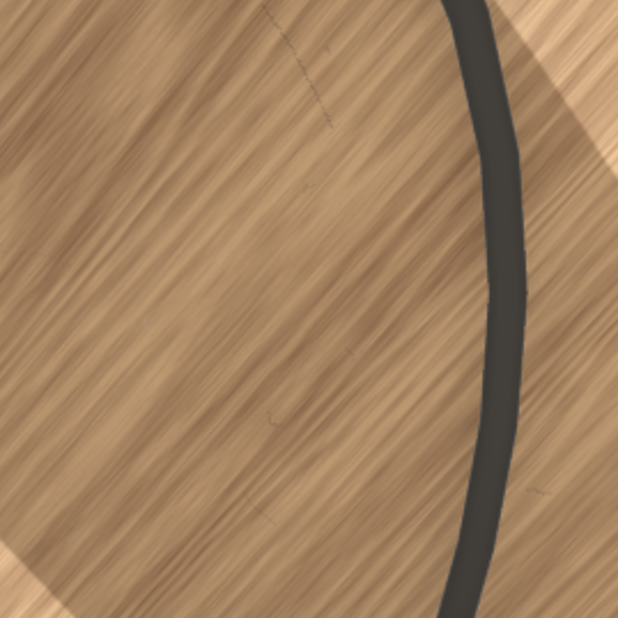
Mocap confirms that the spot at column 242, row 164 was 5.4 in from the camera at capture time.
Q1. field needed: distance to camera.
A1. 5.4 in

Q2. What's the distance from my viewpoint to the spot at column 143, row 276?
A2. approx. 5.5 in

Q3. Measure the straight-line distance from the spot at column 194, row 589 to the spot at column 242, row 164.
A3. approx. 2.9 in

